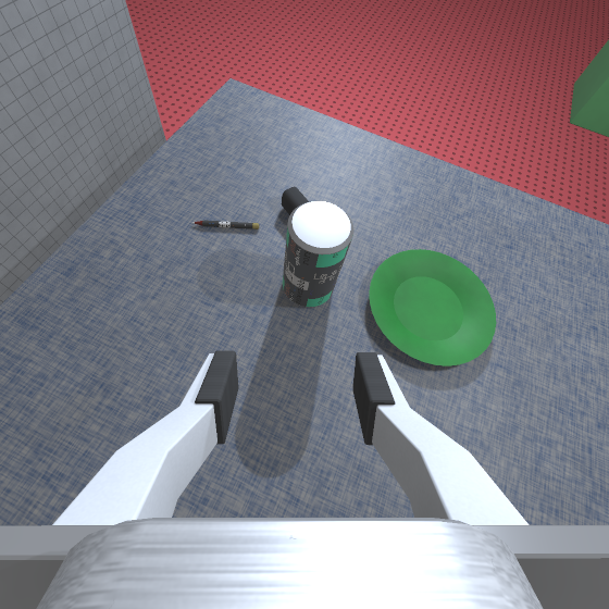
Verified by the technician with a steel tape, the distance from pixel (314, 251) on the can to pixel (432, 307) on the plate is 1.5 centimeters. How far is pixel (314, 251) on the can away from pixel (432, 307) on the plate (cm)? Roughly 20.4 centimeters. The 1.5 centimeters figure must have the wrong number or unit.
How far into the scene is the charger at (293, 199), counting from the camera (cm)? About 46.4 centimeters
